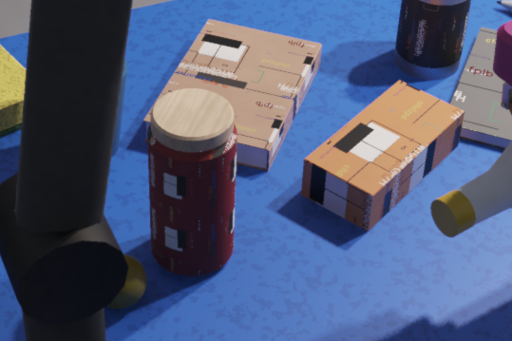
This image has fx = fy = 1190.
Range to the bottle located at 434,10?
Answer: Somewhere near 1.14 m.
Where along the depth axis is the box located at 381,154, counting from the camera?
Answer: About 1.033 m from the camera.
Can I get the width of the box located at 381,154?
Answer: About 0.082 m.
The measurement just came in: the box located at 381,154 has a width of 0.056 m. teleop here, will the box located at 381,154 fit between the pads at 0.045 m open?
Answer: No.
